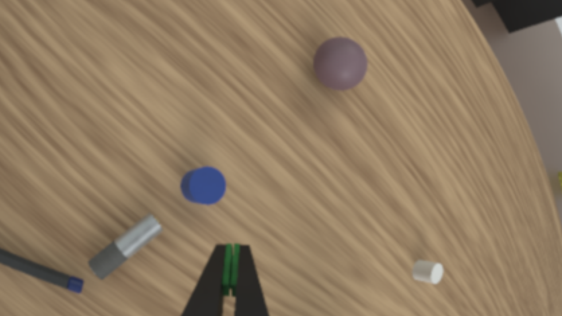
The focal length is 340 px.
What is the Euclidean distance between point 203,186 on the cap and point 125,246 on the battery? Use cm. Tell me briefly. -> Close to 5.9 cm.
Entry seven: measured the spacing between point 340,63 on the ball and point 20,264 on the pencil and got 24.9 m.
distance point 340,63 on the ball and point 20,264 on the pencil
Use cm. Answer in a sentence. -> That 24.9 m doesn't fit this picture. I'd estimate 24.9 cm.
